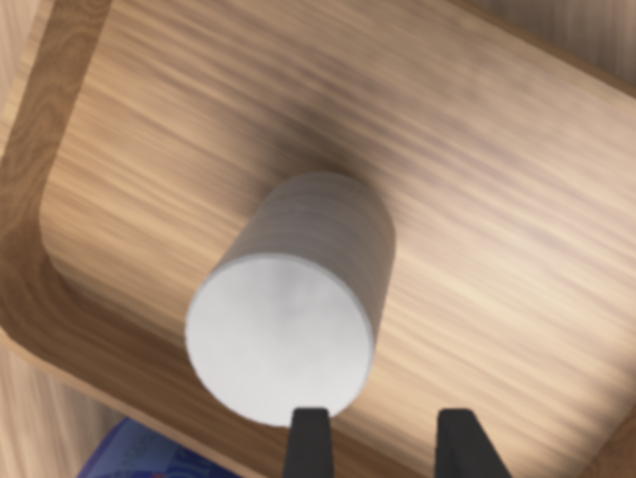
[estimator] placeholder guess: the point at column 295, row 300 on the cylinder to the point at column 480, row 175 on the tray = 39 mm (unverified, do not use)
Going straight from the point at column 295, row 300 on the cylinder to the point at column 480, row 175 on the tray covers 73 mm.
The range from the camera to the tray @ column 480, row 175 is 214 mm.
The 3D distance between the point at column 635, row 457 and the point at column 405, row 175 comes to 93 mm.
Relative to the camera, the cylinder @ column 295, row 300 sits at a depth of 166 mm.
